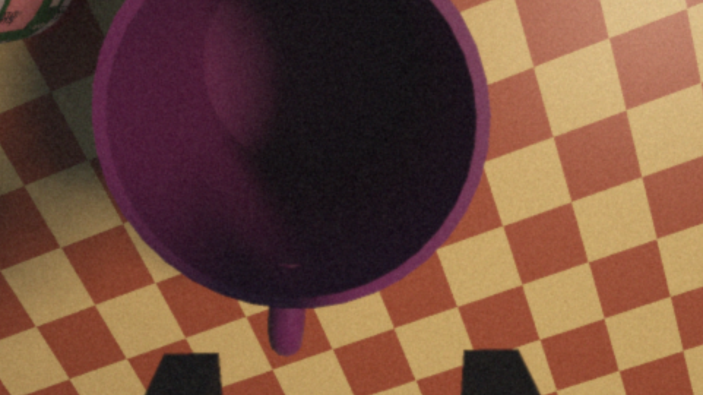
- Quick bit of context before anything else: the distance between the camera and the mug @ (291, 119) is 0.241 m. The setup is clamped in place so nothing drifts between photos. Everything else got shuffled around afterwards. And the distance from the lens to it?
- Measured from the camera, the mug @ (291, 119) is 0.241 m away.
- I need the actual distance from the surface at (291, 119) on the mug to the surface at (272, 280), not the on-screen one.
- A straight line from the surface at (291, 119) on the mug to the surface at (272, 280) would be 0.098 m long.
